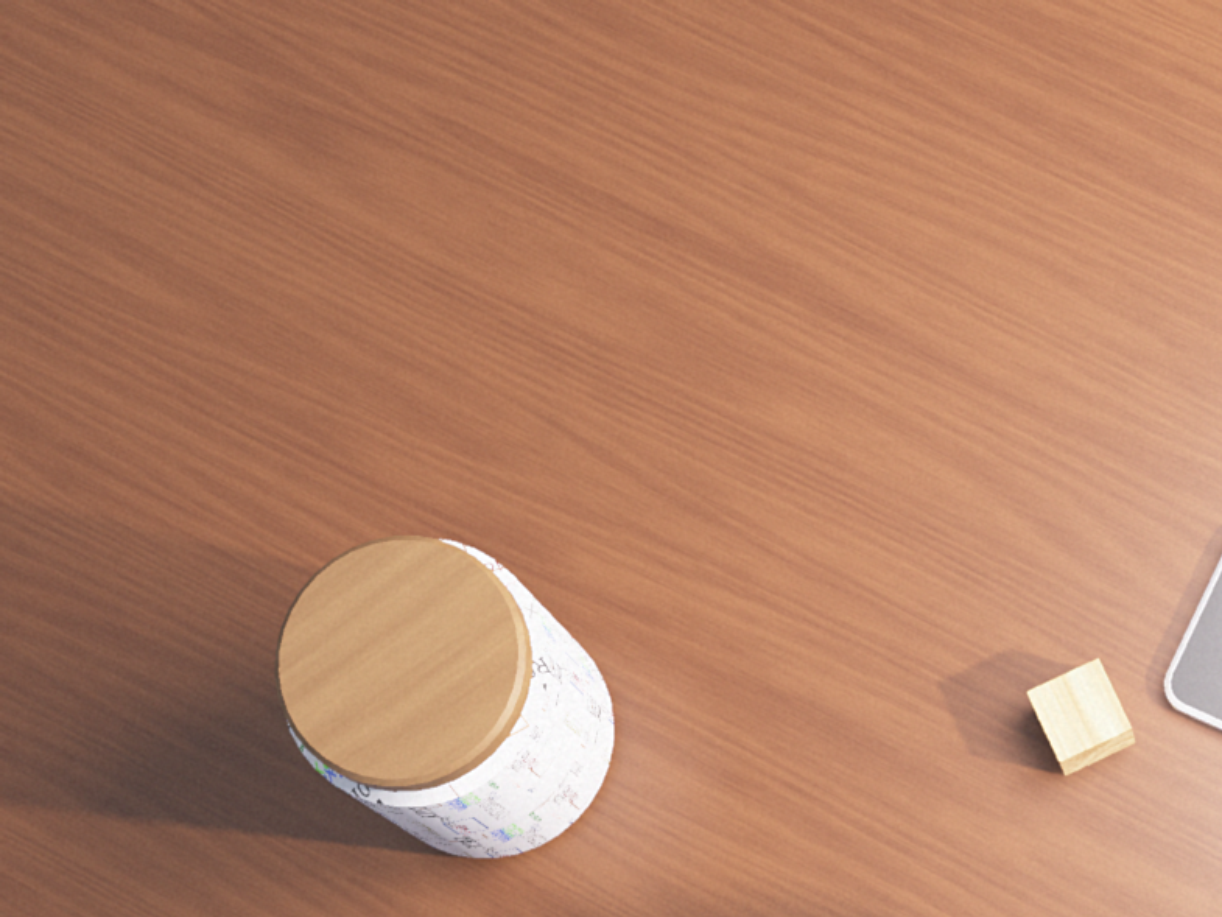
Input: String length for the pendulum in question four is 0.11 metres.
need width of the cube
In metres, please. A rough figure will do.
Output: 0.03 metres
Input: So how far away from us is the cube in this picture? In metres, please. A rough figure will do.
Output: 1.22 metres
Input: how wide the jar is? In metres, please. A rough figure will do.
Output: 0.09 metres
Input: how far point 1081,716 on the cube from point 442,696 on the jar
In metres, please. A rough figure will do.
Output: 0.23 metres
